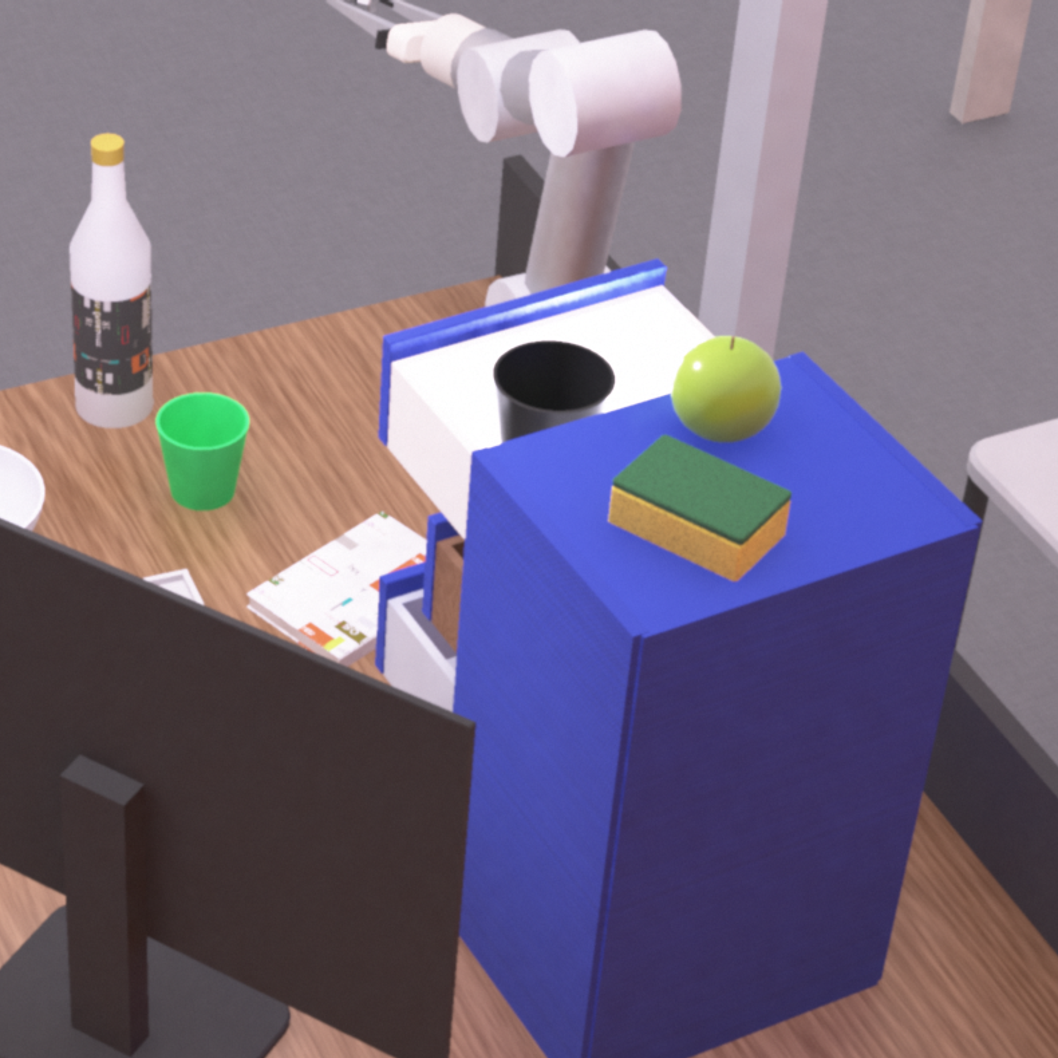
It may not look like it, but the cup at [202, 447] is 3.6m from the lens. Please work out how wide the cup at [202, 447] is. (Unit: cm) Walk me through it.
Depth ≈ 360.0 cm (given)
Edge pixels: (162, 451), (243, 451)
Size in pixels = 243 - 162 = 81 px
Focal length ≈ 2910 px
True size = depth * size in pixels / focal length = 360.0 * 81 / 2910 = 10.0 cm
